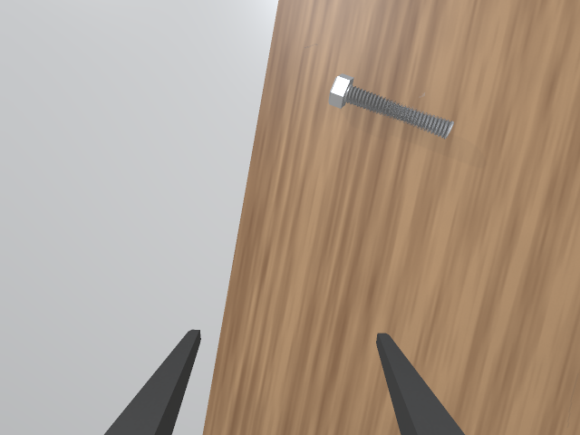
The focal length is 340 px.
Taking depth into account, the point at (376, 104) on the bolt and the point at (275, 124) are 6.1 centimetres apart.
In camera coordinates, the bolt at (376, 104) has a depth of 18.1 centimetres.
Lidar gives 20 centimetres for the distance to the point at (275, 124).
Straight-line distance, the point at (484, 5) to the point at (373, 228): 12.7 centimetres.
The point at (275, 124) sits 20 centimetres from the camera.
